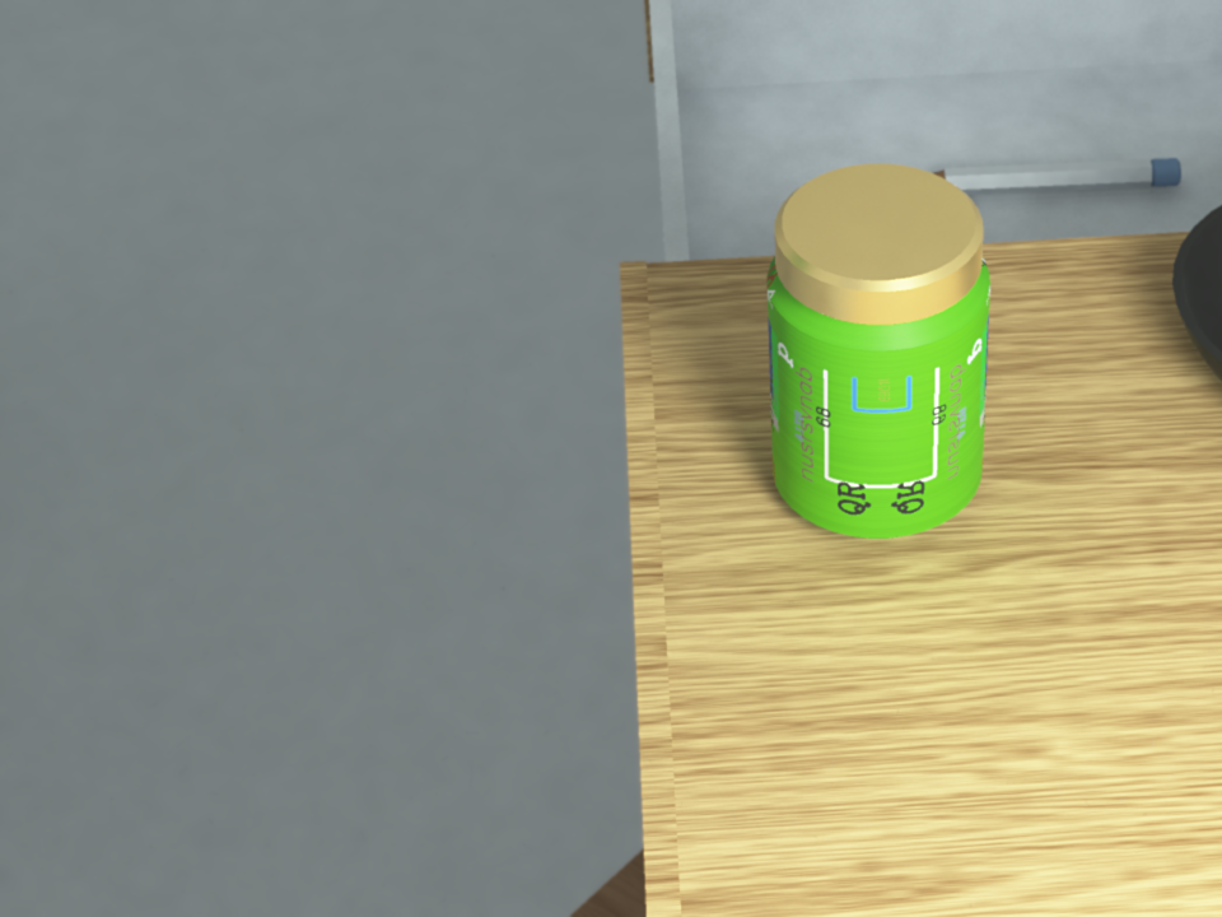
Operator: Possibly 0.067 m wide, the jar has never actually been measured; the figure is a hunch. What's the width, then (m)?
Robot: ~0.059 m
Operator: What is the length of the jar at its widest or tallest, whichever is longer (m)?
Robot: ~0.105 m
